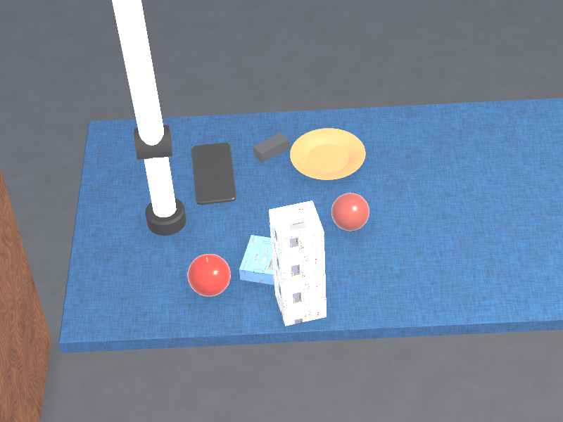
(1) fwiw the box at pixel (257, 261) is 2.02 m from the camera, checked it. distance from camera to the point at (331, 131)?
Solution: roughly 2.26 m
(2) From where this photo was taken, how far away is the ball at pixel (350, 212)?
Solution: roughly 2.05 m
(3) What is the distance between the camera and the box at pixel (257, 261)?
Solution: 2.02 m
